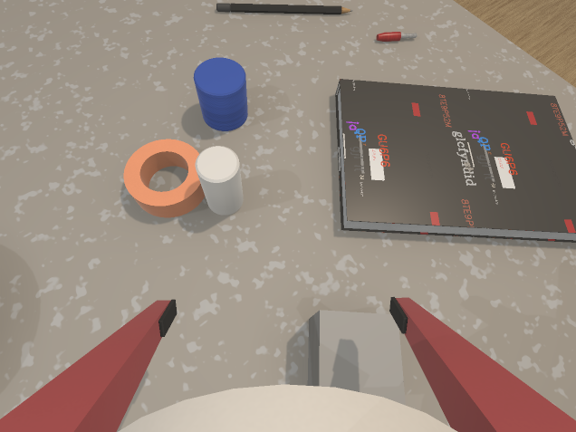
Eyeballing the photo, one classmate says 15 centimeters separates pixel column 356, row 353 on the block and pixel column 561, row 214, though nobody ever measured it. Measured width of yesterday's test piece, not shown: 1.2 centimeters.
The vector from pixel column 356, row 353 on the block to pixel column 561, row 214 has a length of 18.8 centimeters.
